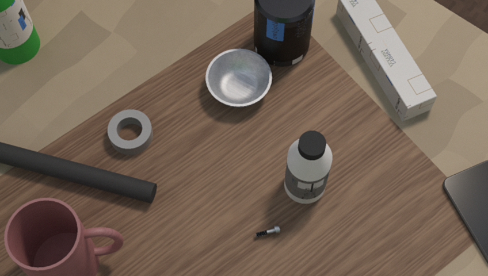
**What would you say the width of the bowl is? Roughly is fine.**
8 cm

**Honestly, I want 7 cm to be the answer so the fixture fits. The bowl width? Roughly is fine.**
8 cm

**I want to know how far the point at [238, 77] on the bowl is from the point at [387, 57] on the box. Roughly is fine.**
19 cm

